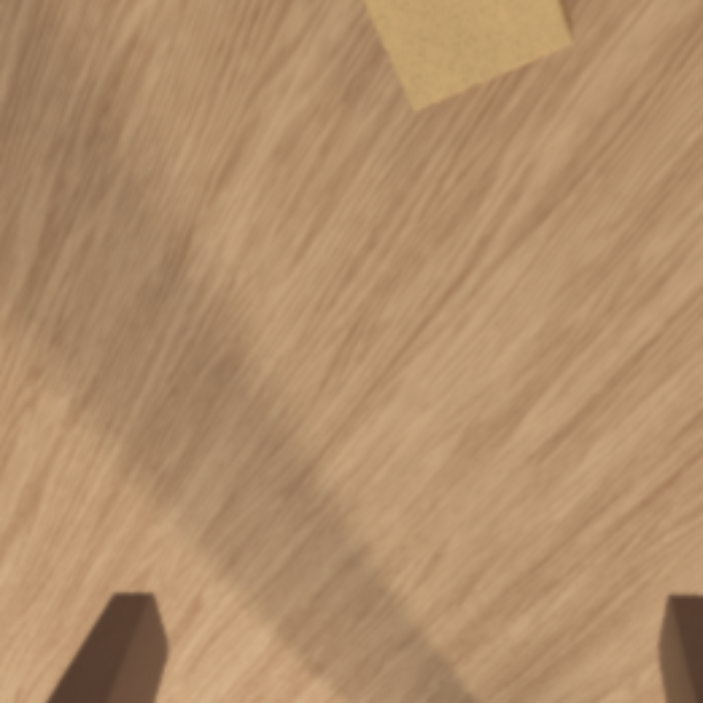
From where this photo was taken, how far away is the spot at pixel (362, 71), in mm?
around 368 millimeters
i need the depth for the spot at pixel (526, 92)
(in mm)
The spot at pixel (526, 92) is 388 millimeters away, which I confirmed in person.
388 millimeters
